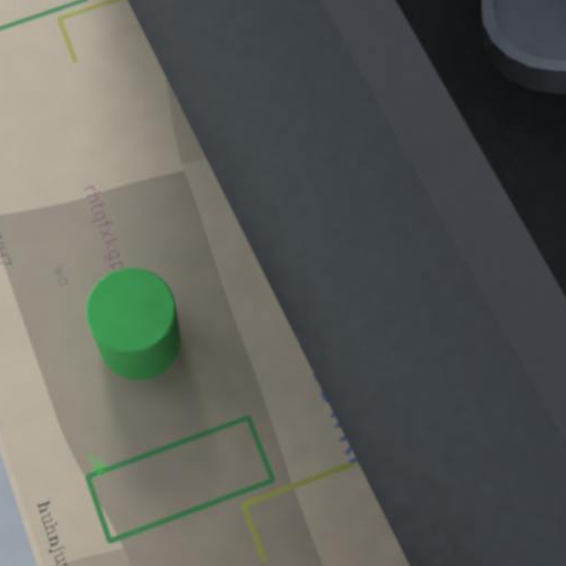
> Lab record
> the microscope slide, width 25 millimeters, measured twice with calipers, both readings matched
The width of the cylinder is 23 millimeters.
